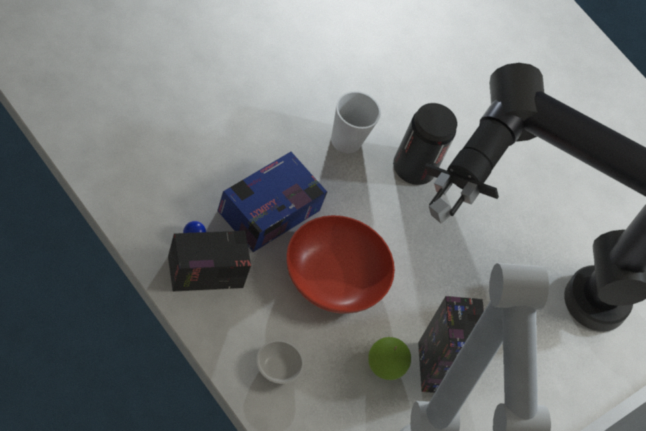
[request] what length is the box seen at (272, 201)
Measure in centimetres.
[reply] roughly 17 centimetres
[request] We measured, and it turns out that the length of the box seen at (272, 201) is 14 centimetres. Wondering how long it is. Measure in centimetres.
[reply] 14 centimetres
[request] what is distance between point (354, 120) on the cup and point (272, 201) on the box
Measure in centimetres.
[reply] roughly 23 centimetres
